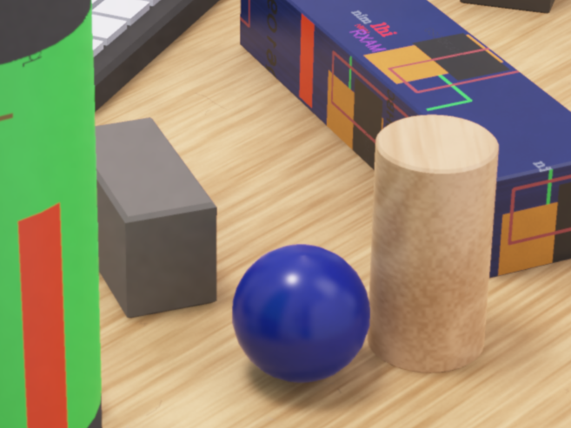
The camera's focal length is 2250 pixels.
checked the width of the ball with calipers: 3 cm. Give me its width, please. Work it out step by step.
True size = 3.0 cm (as stated)
No estimate is needed, so the answer is 3.0 cm.
